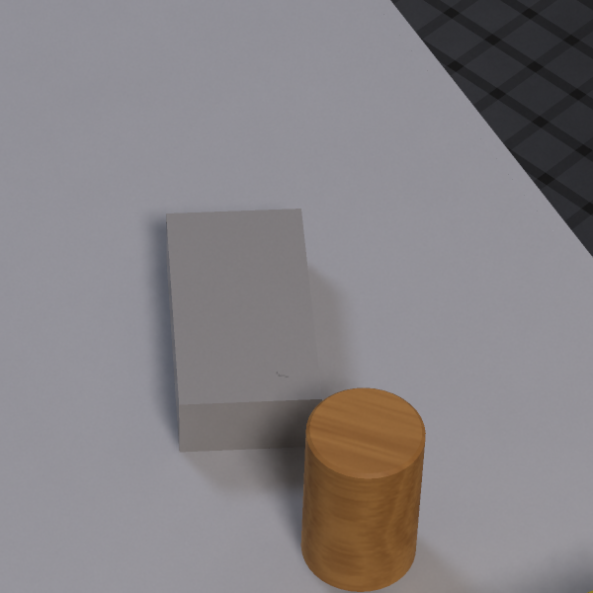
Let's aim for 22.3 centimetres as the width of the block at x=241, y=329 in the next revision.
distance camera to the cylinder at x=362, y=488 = 61.8 centimetres
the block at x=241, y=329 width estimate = 3.1 centimetres
